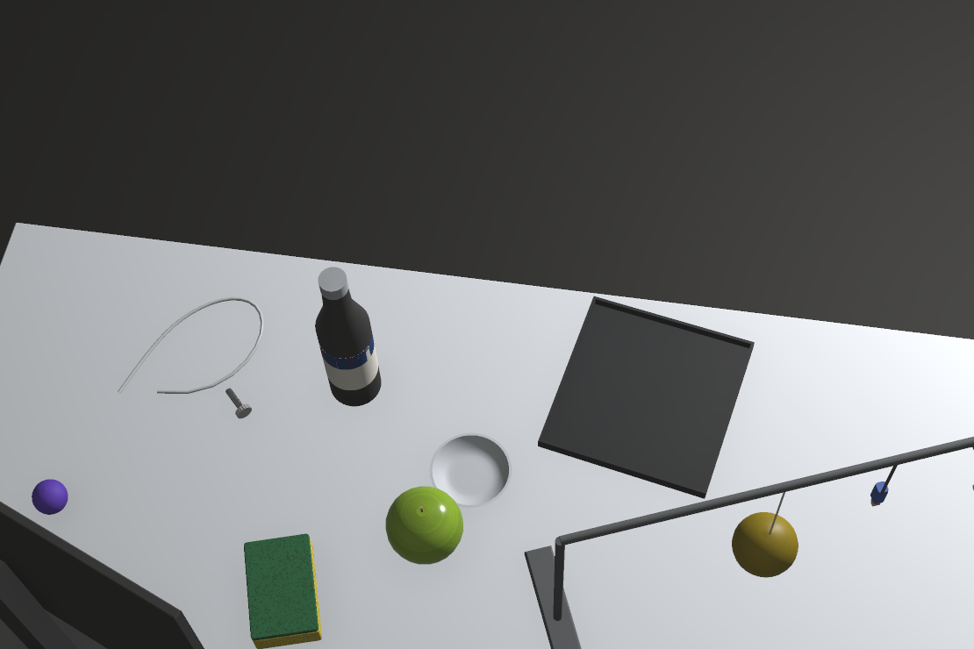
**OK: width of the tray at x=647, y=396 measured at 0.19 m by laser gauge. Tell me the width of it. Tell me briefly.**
0.19 m wide.

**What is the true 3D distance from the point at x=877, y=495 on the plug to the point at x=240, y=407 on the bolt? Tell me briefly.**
I get 0.69 m.

